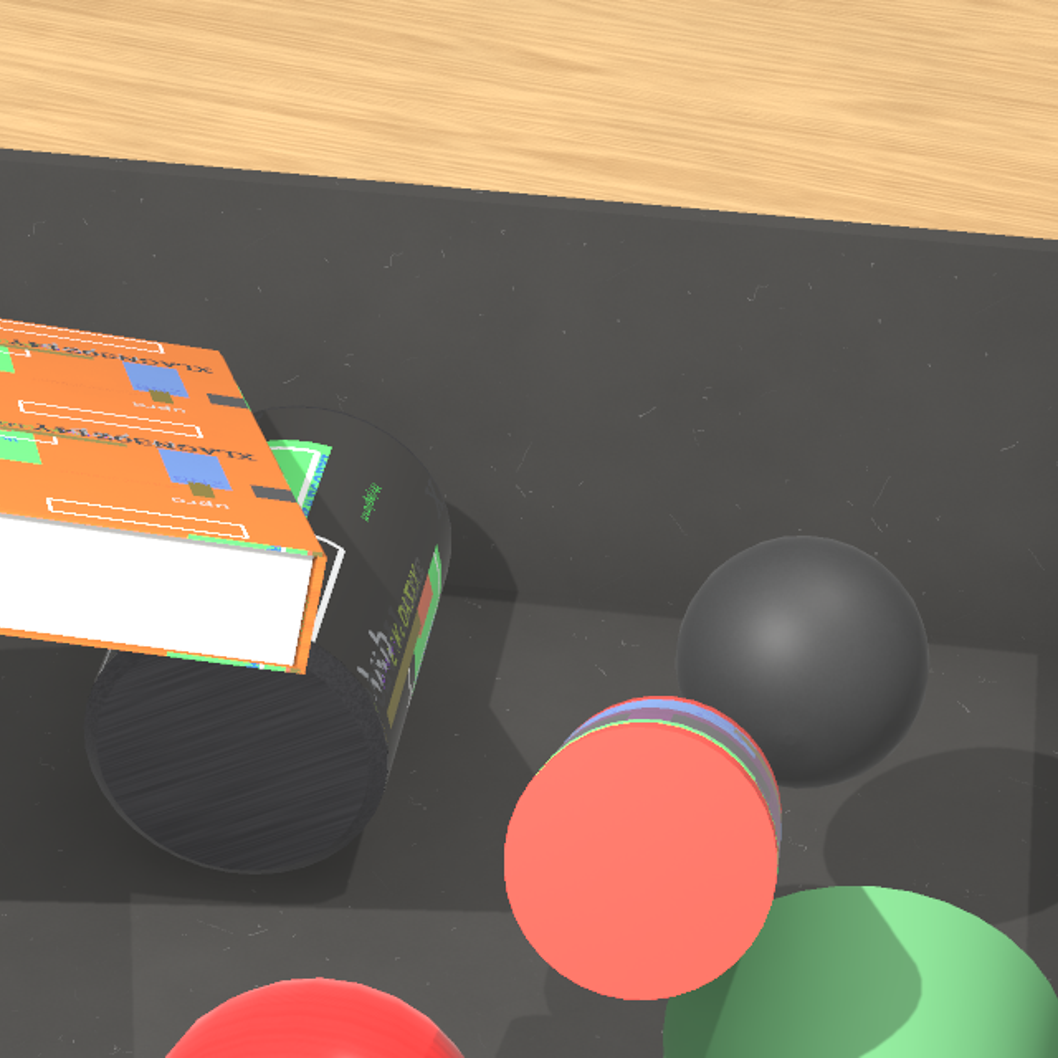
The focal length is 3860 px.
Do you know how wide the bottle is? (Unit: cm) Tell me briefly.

About 5.1 cm.

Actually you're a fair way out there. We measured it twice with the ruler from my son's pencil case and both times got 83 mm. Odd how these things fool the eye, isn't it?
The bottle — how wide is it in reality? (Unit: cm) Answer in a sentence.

No need to estimate: it's 8.3 cm.

